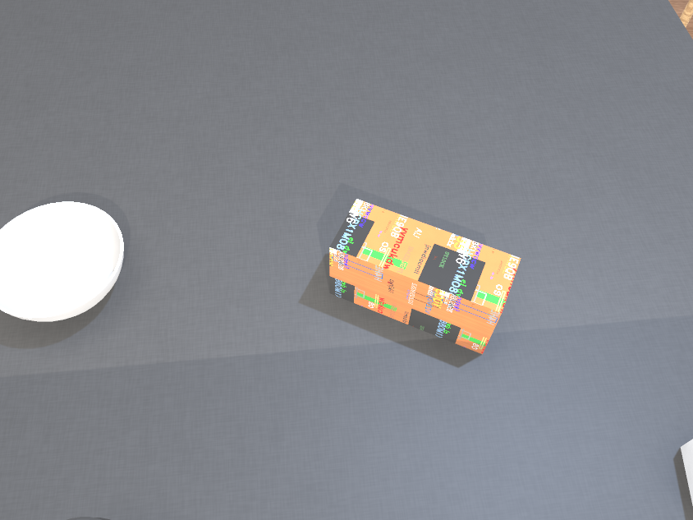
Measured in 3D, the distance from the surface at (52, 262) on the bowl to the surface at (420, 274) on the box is 39 cm.
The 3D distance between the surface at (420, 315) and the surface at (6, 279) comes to 41.5 cm.
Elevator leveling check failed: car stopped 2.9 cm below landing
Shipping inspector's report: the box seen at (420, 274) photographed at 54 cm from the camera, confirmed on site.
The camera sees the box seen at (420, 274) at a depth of 54 cm.
